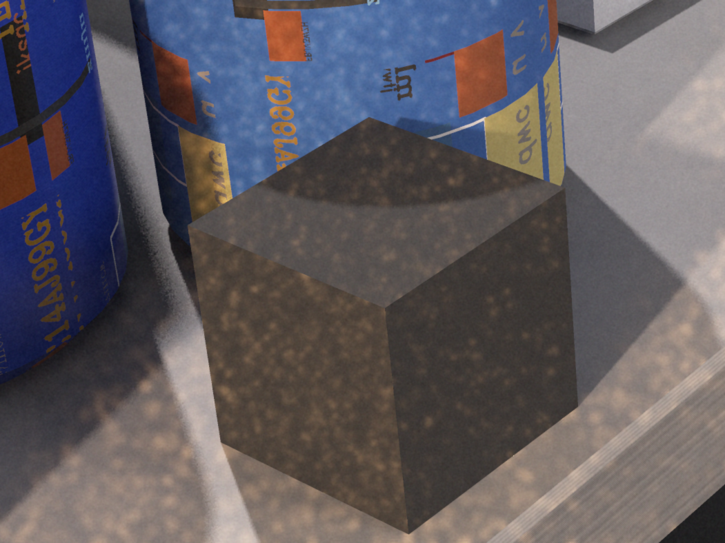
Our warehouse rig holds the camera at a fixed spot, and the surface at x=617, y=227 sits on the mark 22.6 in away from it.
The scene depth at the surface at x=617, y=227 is 22.6 in.
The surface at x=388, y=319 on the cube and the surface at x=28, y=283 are 4 in apart.
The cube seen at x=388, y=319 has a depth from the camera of 18.1 in.
